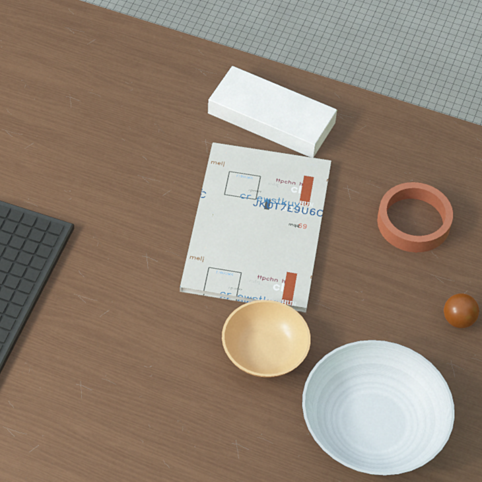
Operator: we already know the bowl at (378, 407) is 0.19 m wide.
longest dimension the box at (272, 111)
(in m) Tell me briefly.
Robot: 0.18 m end to end.
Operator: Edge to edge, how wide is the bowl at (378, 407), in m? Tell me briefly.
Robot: No need to estimate: it's 0.19 m.
